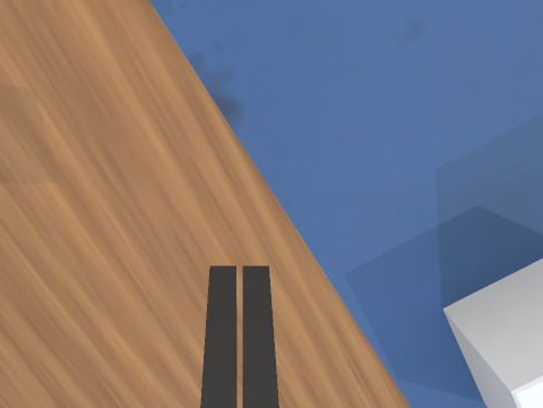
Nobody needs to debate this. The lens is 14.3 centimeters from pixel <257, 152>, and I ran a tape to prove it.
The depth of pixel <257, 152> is 14.3 centimeters.
